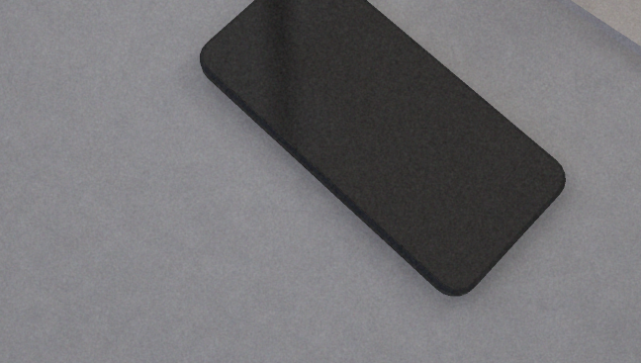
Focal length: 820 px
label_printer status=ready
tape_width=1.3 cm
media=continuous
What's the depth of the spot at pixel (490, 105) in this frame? 35 cm
